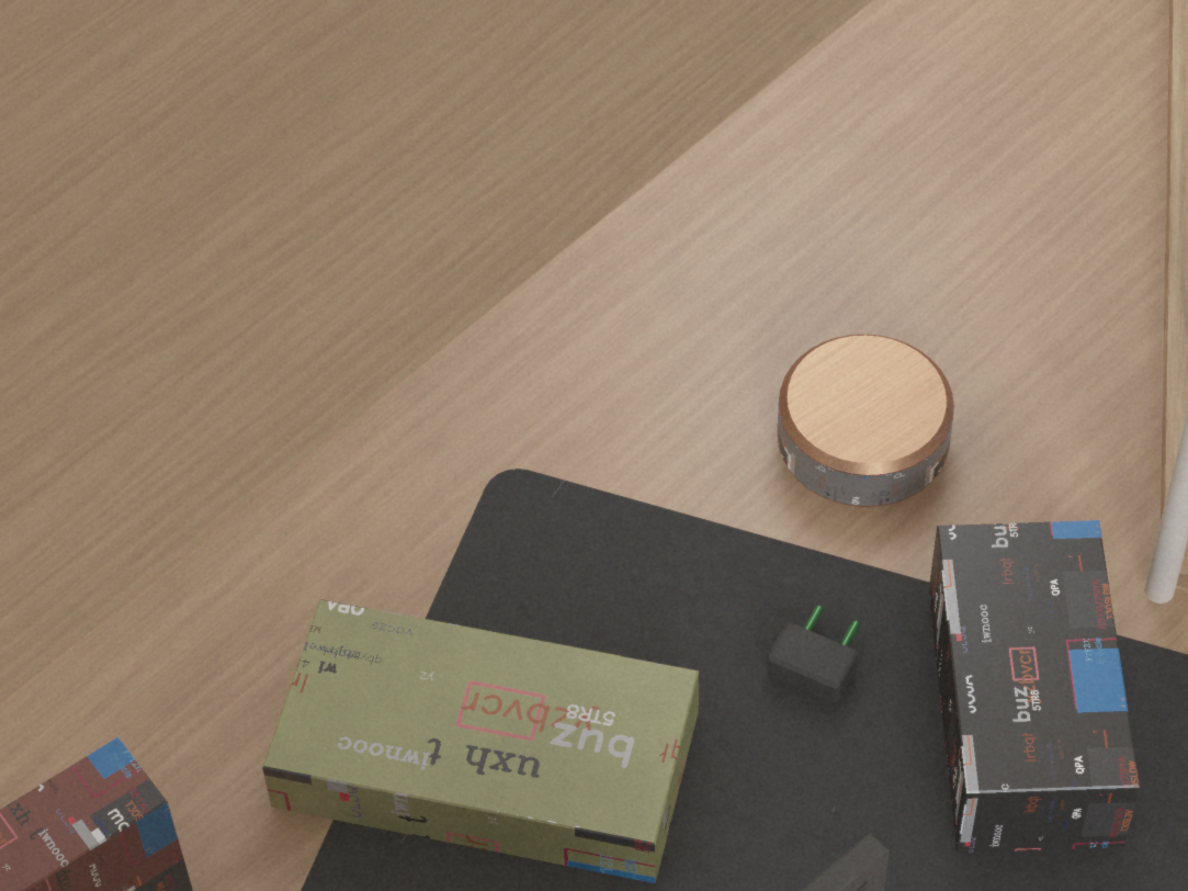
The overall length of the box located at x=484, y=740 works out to 0.18 m.
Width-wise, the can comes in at 0.08 m.
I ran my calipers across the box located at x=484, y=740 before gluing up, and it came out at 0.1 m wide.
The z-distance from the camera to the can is 1.46 m.
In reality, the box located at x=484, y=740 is 0.1 m wide.
